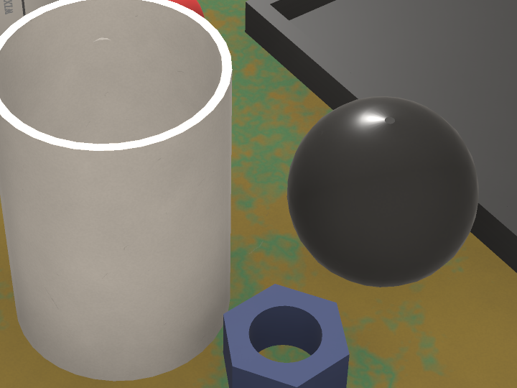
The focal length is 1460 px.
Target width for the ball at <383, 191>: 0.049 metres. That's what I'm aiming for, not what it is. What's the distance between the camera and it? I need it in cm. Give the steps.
Physical size ≈ 6.5 cm
Edges: (287, 191), (478, 191)
Size in pixels = 478 - 287 = 191 px
Depth = focal length · physical size / size in pixels = 1460 · 6.5 / 191 = 49.7 cm
